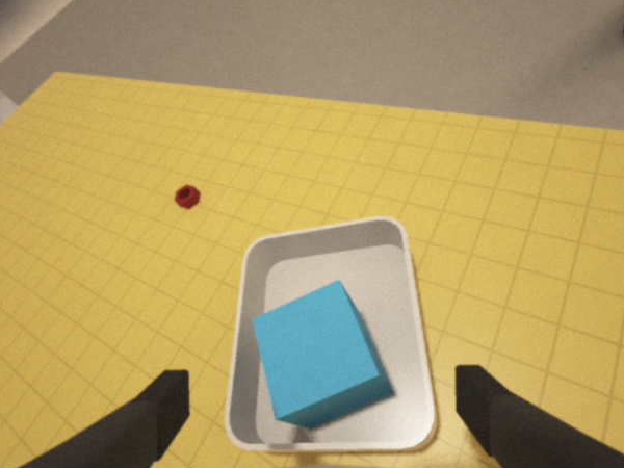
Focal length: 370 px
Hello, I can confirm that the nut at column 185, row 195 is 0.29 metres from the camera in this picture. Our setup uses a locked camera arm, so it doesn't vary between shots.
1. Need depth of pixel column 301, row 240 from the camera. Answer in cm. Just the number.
21
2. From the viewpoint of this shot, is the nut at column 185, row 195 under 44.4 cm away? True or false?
true
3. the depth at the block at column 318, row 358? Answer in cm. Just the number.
14.8
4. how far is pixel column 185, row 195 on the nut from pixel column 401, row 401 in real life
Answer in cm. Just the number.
21.4
